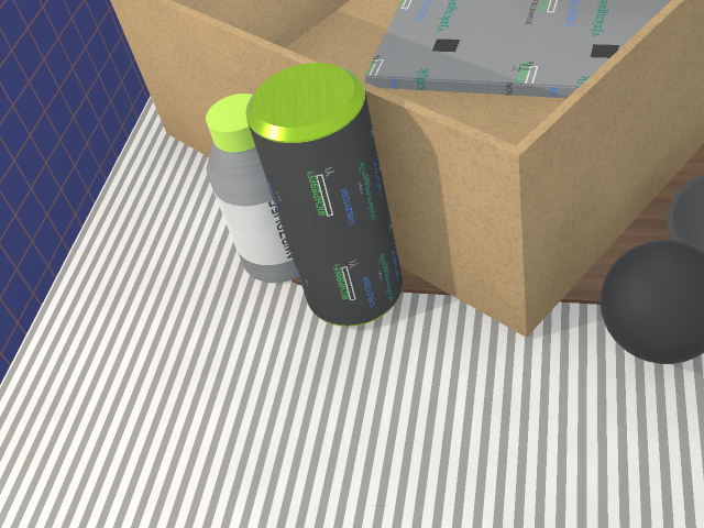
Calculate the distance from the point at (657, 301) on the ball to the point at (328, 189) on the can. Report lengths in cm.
15
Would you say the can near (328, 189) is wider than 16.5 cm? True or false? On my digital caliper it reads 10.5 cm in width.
False.
